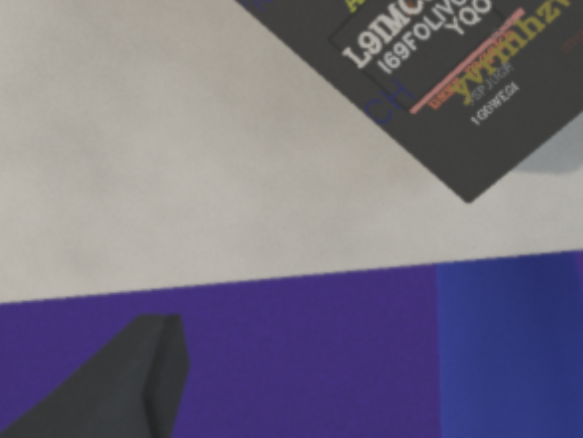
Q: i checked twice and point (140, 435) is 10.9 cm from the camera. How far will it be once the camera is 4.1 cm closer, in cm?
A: 6.8 cm
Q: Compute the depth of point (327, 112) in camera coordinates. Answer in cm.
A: 26.5 cm
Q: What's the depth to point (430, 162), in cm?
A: 24.5 cm
